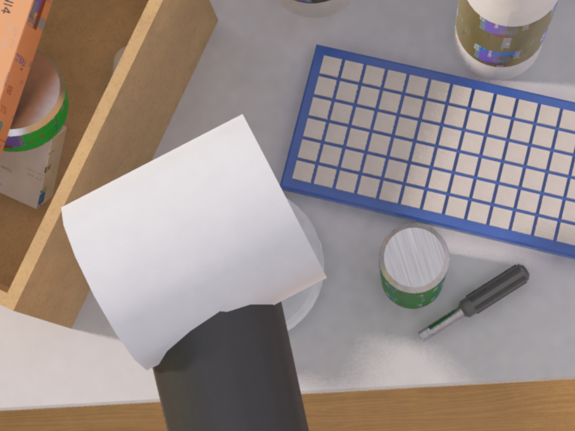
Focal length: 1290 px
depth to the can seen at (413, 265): 963 mm
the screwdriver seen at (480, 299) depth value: 1071 mm
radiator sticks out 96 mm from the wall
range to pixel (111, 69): 1146 mm
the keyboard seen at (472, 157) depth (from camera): 1091 mm
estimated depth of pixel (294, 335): 1097 mm
